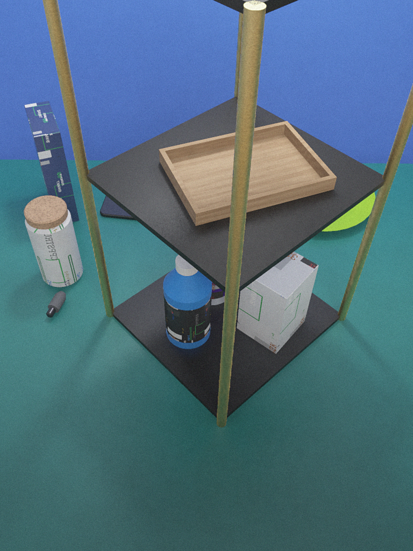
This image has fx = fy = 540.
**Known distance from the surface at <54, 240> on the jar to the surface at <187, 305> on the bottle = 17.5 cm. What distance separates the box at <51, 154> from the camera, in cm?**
65.2 cm.

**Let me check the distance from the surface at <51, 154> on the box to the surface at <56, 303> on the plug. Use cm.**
18.1 cm.

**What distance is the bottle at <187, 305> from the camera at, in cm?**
54.1 cm.

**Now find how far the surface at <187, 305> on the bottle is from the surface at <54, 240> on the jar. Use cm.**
17.5 cm.

